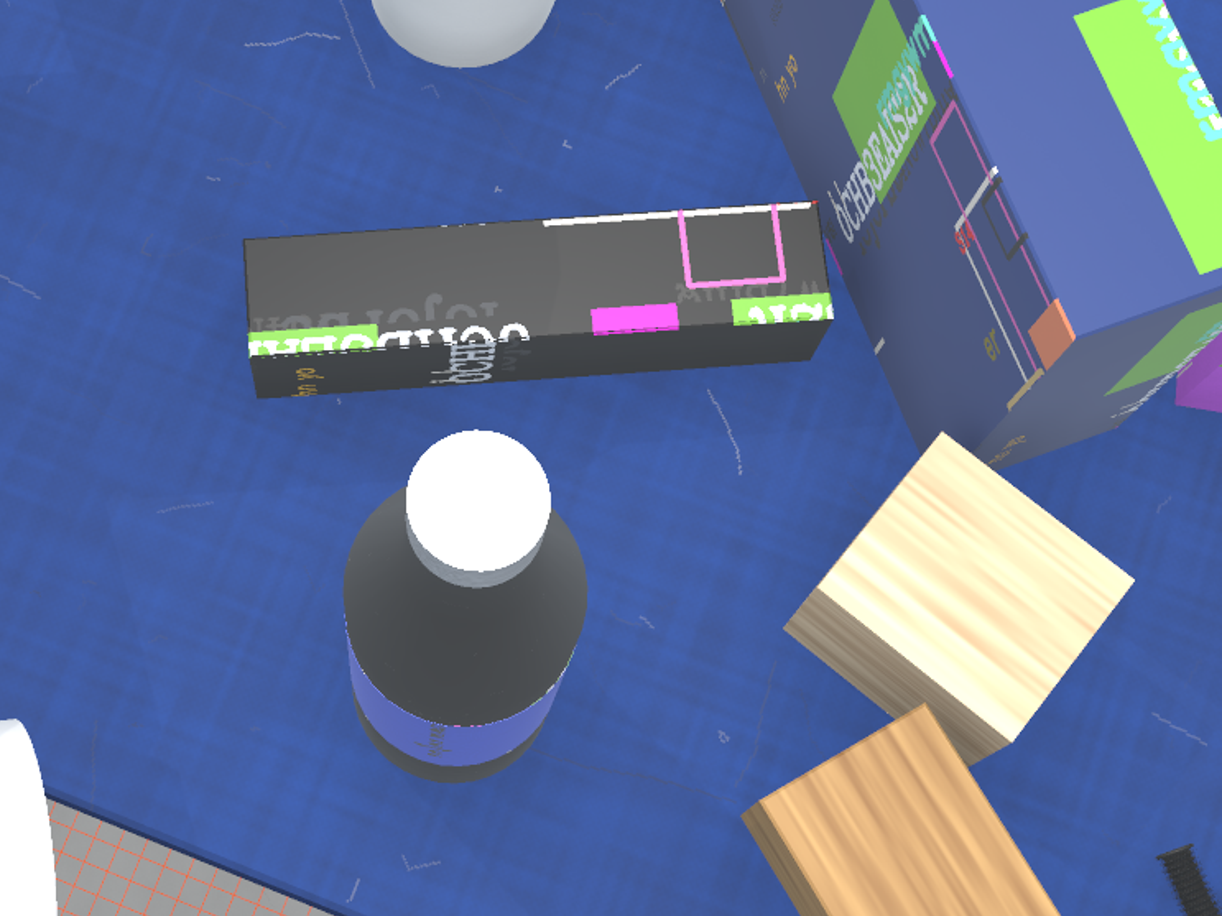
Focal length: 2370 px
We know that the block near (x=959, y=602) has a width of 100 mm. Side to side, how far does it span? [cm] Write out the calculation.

True size ≈ 10.0 cm (your figure)
No estimate is needed, so the answer is 10.0 cm.
